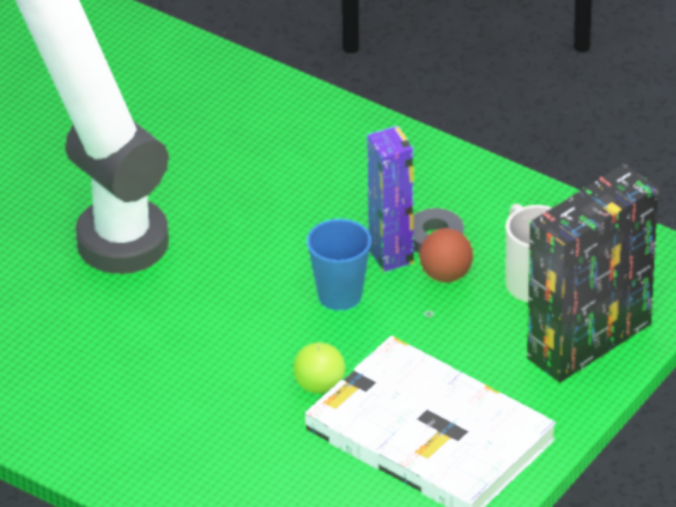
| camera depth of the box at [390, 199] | 499 centimeters |
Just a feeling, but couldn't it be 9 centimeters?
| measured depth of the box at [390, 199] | 499 centimeters |
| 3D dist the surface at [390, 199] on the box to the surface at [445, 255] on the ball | 10 centimeters |
